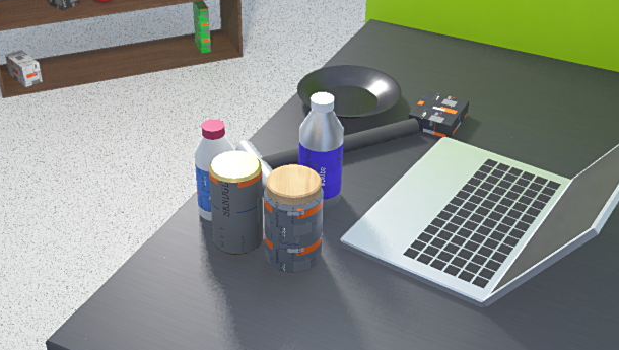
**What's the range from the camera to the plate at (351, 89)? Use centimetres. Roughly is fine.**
145 cm.

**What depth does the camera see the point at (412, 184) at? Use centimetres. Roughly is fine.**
122 cm.

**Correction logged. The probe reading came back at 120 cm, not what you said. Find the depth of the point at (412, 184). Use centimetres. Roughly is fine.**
120 cm.

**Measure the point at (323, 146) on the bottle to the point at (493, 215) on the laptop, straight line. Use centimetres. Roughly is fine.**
25 cm.

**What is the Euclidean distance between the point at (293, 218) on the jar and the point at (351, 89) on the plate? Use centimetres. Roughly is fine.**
47 cm.

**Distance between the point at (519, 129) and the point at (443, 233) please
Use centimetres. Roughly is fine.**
32 cm.

